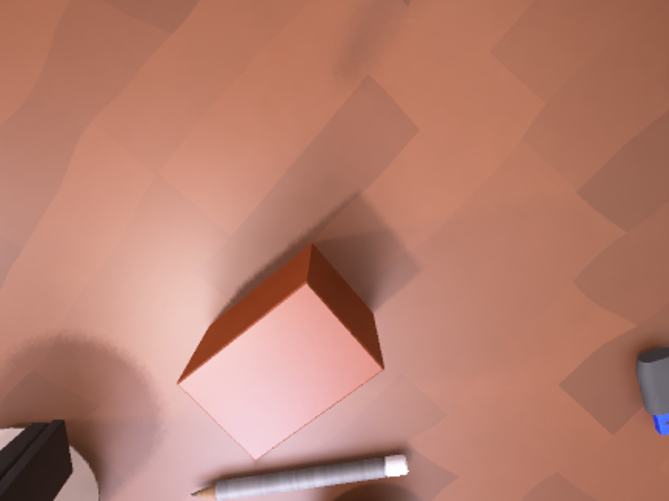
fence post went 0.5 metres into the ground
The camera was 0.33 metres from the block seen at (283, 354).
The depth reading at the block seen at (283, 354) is 0.33 metres.
